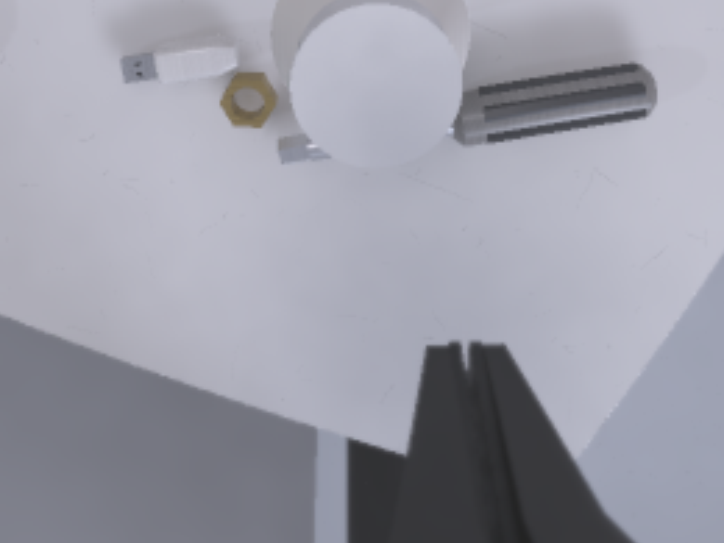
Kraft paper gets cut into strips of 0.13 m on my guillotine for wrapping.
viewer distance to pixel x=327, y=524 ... 1.676 m
